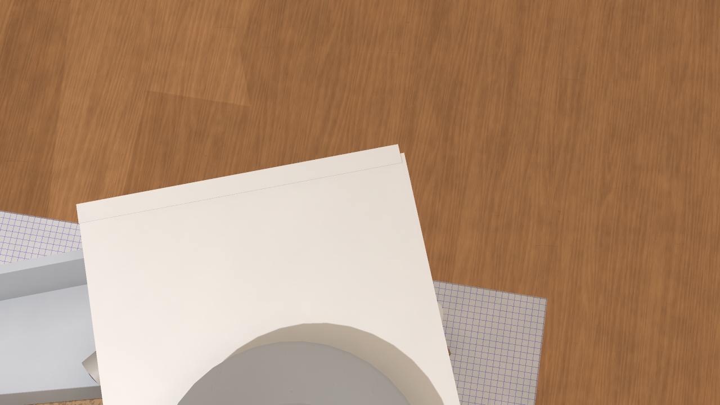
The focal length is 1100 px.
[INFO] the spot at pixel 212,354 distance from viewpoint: 86.5 centimetres.
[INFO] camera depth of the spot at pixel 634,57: 227 centimetres.
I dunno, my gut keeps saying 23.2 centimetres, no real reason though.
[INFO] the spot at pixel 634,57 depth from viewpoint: 227 centimetres.
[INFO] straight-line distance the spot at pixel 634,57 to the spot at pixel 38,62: 123 centimetres.
